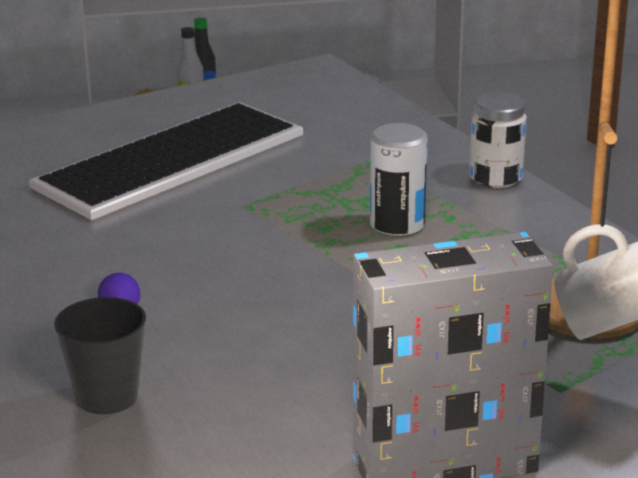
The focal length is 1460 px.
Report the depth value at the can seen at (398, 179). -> ~1.69 m
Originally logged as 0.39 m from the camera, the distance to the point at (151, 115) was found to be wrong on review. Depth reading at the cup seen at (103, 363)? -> ~1.38 m
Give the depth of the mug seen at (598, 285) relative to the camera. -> ~1.38 m
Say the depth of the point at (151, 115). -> ~2.07 m
